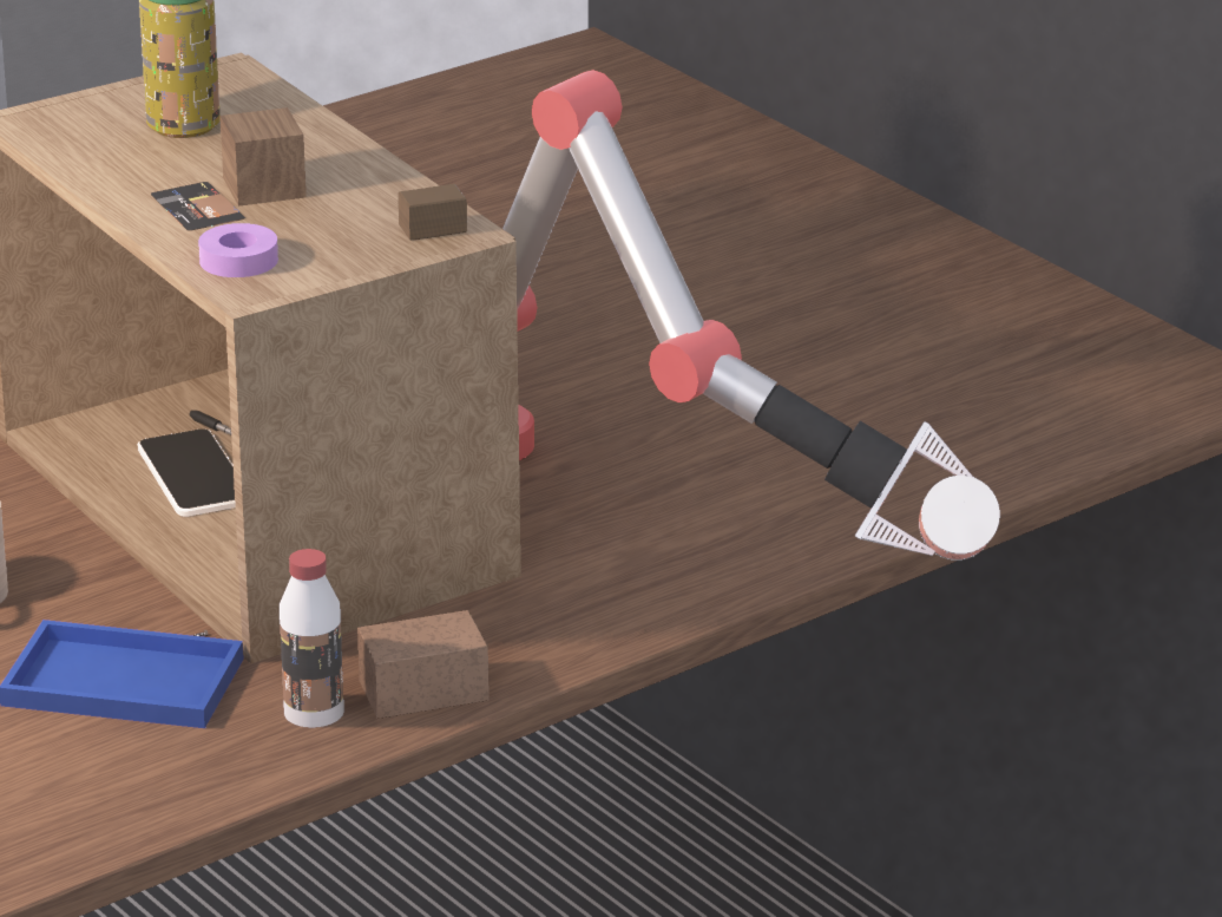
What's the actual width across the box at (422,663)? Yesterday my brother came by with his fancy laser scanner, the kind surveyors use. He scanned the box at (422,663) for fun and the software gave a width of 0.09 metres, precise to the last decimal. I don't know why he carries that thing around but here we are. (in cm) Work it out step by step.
Real span ≈ 9.0 cm (from the question)
So the width is 9.0 cm.
